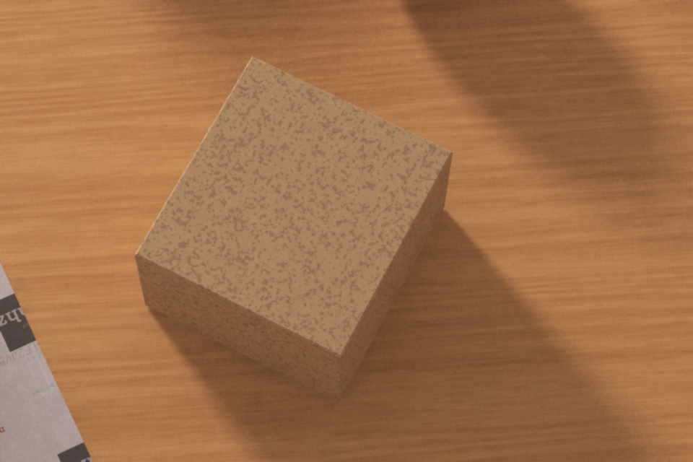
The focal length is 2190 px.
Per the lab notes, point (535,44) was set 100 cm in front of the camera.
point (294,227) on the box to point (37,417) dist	14.1 cm
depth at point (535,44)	100 cm
